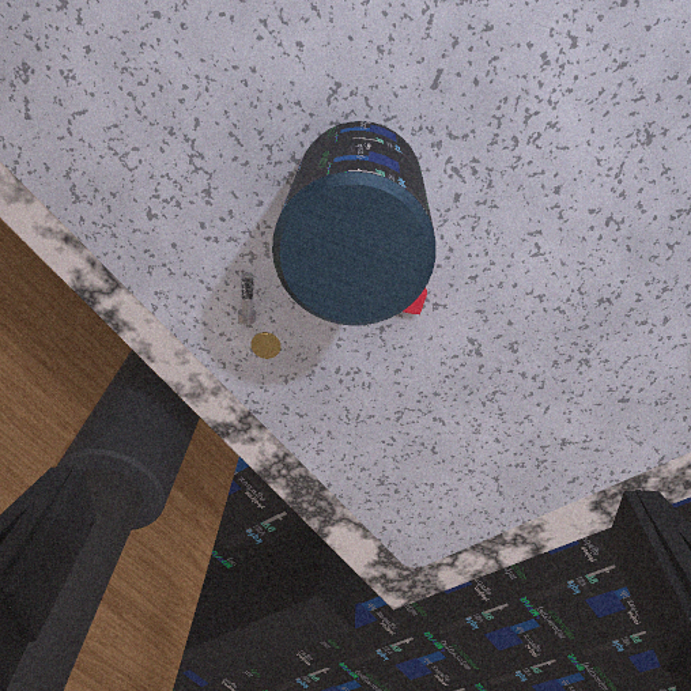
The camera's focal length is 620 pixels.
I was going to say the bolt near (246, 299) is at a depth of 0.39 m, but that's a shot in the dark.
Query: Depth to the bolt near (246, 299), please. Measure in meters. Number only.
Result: 0.401
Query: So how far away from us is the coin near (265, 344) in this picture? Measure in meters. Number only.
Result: 0.428
